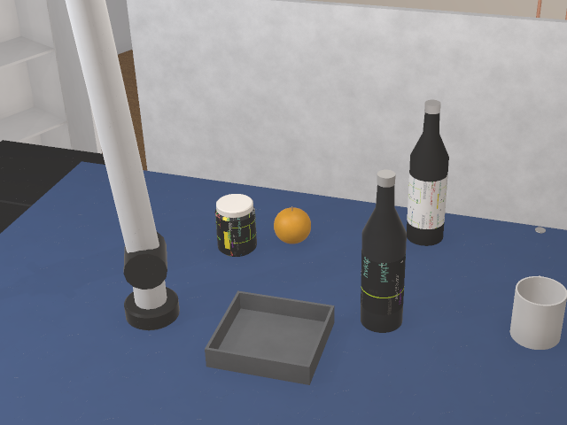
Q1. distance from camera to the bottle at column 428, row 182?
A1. 174 cm

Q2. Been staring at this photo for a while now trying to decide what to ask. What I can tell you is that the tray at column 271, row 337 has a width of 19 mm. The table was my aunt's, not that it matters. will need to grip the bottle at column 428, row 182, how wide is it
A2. 8 cm

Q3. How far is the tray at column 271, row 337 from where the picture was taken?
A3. 157 cm

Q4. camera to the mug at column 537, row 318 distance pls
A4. 149 cm

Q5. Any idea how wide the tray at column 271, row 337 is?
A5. Roughly 19 cm. The 19 mm figure must have the wrong number or unit.

